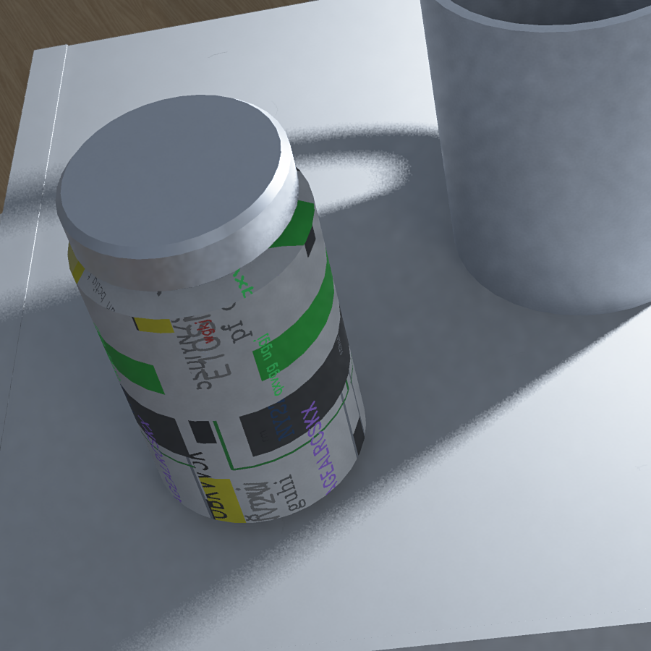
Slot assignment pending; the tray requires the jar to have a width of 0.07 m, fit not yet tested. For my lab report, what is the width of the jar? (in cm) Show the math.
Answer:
Distance: about 34.9 cm
Endpoints: (108, 357), (329, 260)
Size in pixels = sqrt((329 - 108)^2 + (357 - 260)^2) = 241 px
Focal length: about 1340 px
Physical size = distance * size in pixels / focal length = 34.9 * 241 / 1340 = 6.3 cm
